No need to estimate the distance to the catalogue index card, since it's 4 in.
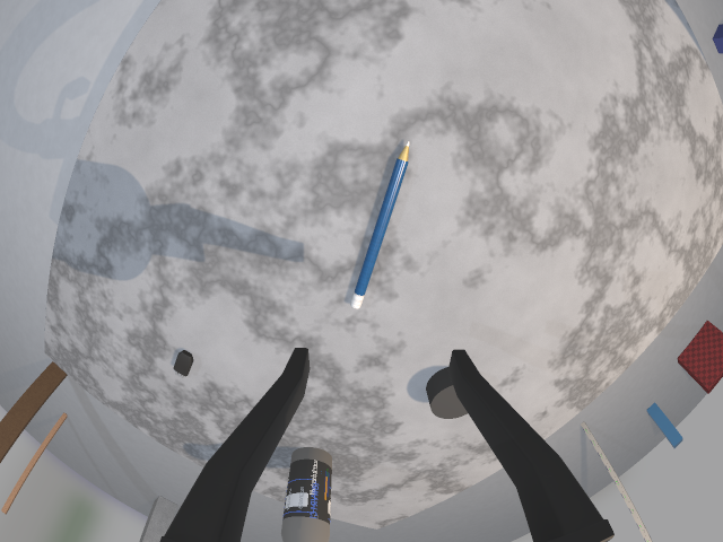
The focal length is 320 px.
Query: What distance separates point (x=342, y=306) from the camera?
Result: 8 in
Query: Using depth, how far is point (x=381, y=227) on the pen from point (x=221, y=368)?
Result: 7 in
